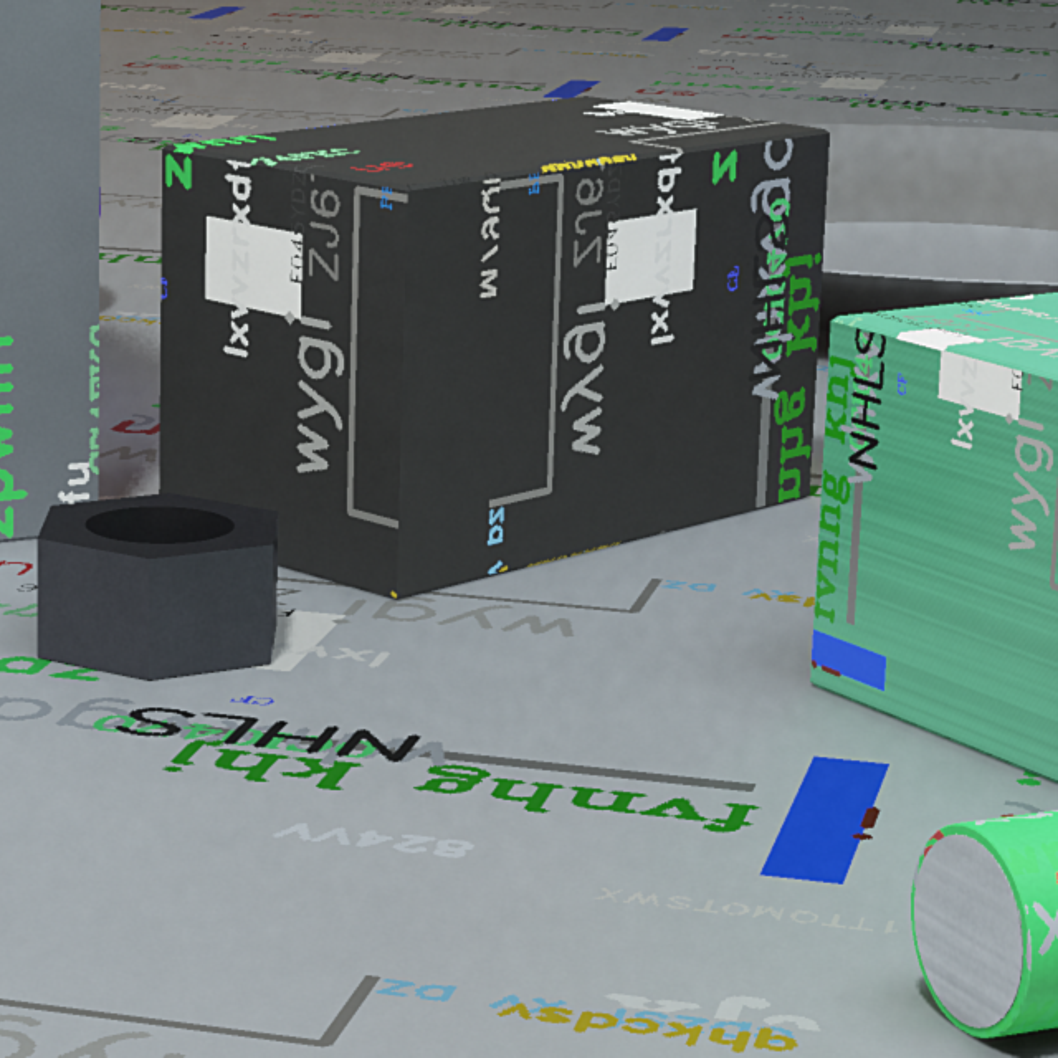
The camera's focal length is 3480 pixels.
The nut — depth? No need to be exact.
56 centimetres

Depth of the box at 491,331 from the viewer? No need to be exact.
61 centimetres

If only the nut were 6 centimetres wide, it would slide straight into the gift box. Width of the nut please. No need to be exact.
4 centimetres

